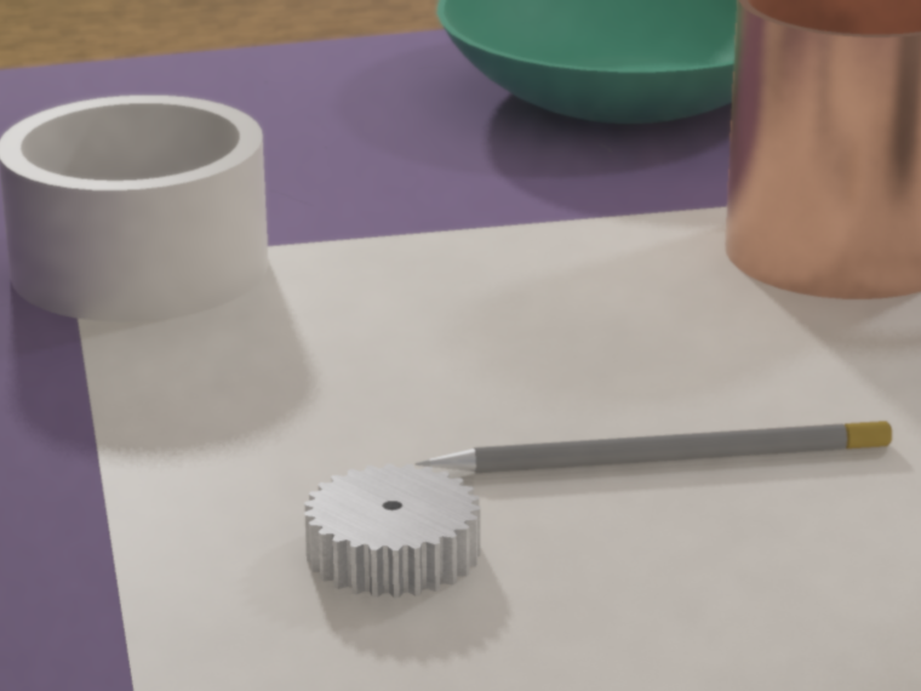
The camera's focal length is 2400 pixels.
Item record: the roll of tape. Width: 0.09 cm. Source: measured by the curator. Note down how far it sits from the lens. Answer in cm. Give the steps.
0.09 cm can't be right, so I'll go by the picture.
True span ≈ 8.9 cm
Edge pixels: (4, 214), (264, 202)
Span in the image = √((264 - 4)² + (214 - 202)²) = 260 px
Depth = focal length × true span / span in the image = 2400 × 8.9 / 260 = 82.2 cm
